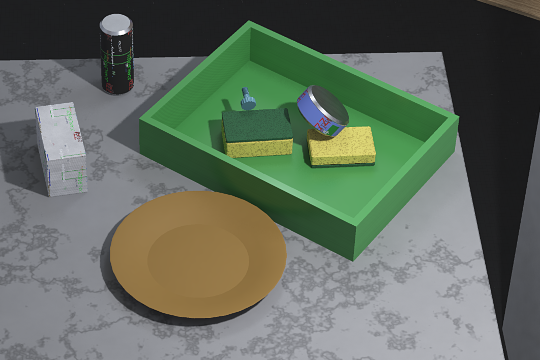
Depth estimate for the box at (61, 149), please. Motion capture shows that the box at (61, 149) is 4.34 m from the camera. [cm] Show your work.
Distance from the camera = 434.0 cm (your figure)
Answer: 434.0 cm
